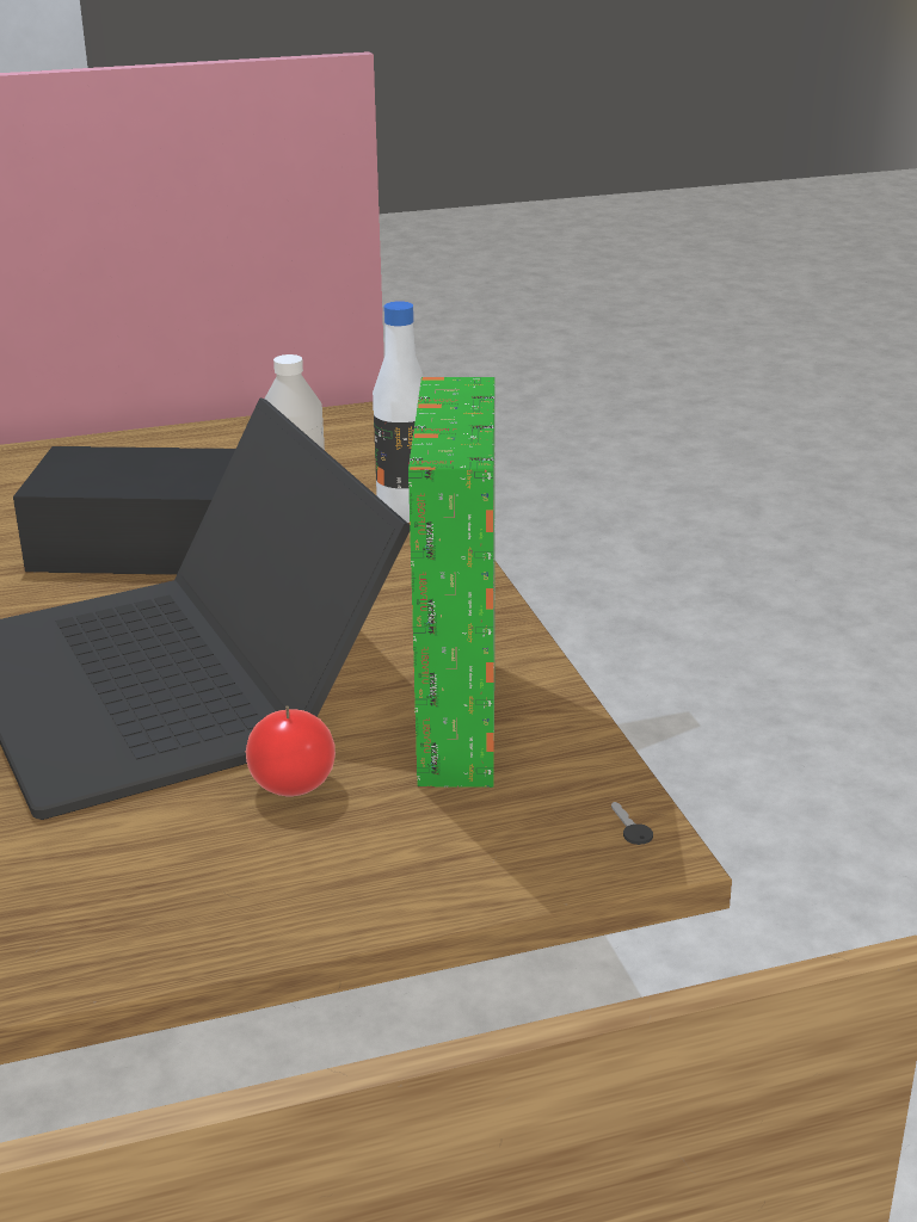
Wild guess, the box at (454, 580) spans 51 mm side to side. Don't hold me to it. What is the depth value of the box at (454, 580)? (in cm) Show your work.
Physical size ≈ 6.1 cm
Opposite edges: (412, 582), (494, 582)
Apparent size = 494 − 412 = 82 px
Focal length ≈ 1540 px
Depth = focal length × physical size / apparent size = 1540 × 6.1 / 82 = 114.6 cm
